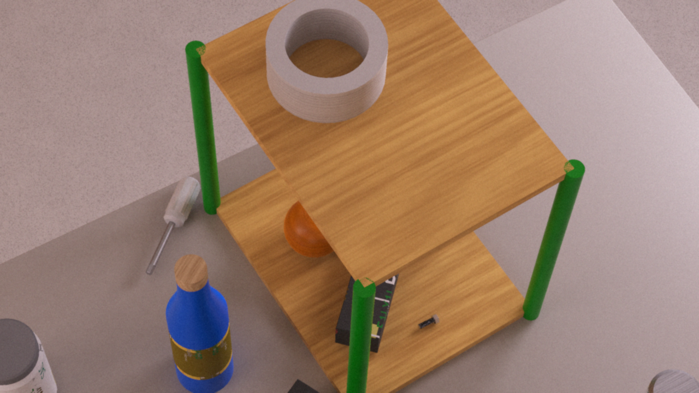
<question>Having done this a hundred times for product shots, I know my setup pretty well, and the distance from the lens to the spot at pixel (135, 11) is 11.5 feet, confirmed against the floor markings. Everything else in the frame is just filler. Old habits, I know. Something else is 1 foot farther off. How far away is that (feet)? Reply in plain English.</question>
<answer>Going by the figure you gave, it's 12.5 feet.</answer>
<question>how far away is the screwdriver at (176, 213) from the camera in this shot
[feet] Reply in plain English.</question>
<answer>Measured from the camera, the screwdriver at (176, 213) is 6.4 feet away.</answer>
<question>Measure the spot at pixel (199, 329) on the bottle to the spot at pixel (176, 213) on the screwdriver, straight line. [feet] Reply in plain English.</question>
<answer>The Euclidean distance from the spot at pixel (199, 329) on the bottle to the spot at pixel (176, 213) on the screwdriver measures 0.9 feet.</answer>
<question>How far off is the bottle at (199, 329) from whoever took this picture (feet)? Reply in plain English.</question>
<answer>The range from the camera to the bottle at (199, 329) is 5.6 feet.</answer>
